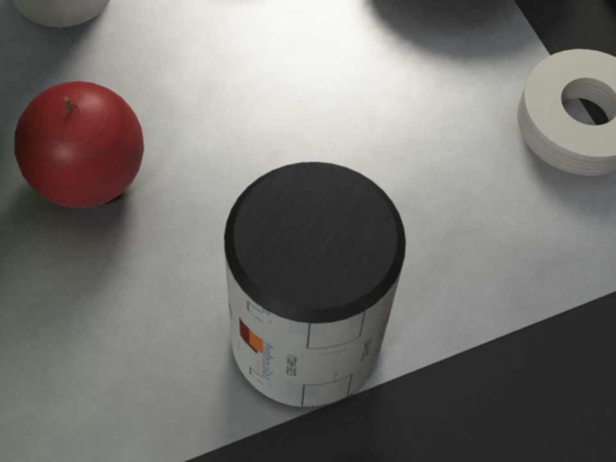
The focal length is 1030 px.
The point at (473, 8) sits 0.615 m from the camera.
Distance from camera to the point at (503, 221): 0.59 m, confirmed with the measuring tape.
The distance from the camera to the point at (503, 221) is 0.59 m.
